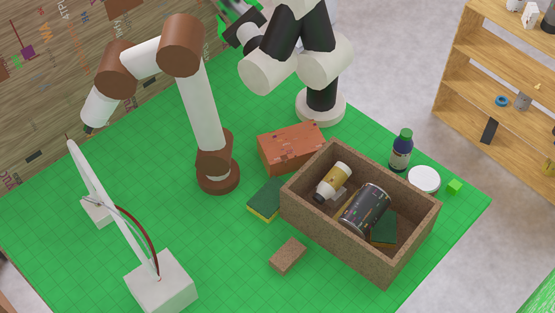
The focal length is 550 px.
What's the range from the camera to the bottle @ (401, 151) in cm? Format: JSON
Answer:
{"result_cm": 133.8}
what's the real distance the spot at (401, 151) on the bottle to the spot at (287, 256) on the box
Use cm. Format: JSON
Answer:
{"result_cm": 37.7}
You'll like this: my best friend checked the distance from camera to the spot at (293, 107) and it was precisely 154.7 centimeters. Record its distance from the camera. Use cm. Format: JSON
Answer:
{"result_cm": 154.7}
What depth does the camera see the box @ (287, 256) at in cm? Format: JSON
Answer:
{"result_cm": 123.7}
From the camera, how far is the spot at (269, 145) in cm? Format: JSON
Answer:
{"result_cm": 138.8}
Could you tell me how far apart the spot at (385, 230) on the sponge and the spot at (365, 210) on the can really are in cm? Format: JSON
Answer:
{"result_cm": 11.2}
